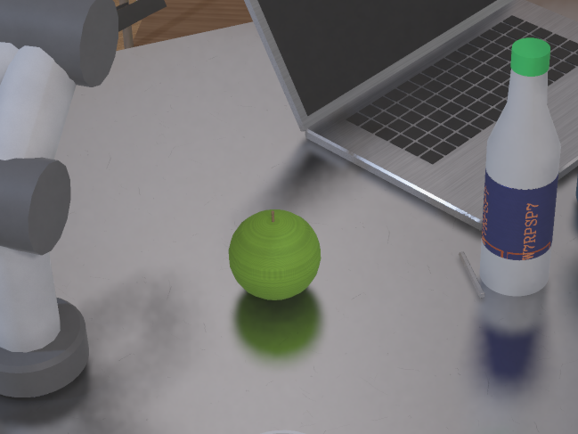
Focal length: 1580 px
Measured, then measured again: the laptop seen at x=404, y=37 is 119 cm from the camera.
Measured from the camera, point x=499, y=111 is 114 cm away.
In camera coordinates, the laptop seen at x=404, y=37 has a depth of 119 cm.
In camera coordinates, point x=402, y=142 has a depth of 111 cm.
